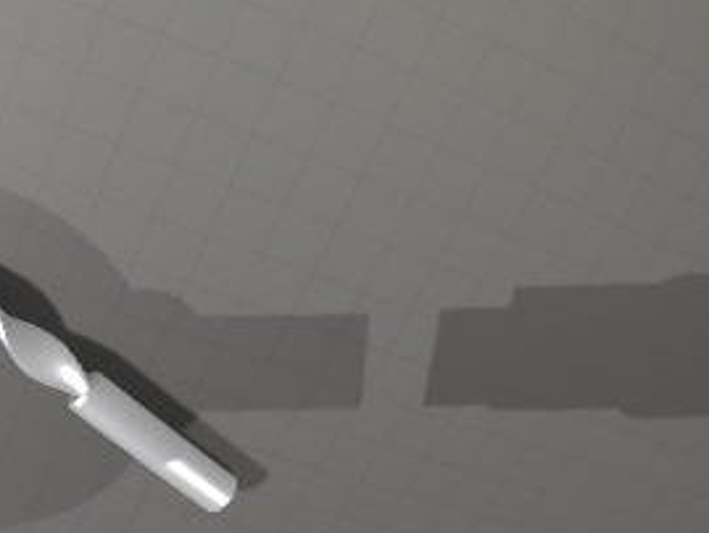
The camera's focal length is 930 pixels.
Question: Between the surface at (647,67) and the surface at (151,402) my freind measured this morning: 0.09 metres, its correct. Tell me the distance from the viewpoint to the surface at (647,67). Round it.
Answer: 0.13 metres

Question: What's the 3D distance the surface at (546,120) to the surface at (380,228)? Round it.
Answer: 0.03 metres

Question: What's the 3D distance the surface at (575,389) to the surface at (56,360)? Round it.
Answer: 0.08 metres

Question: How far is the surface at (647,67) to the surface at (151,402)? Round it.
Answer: 0.09 metres

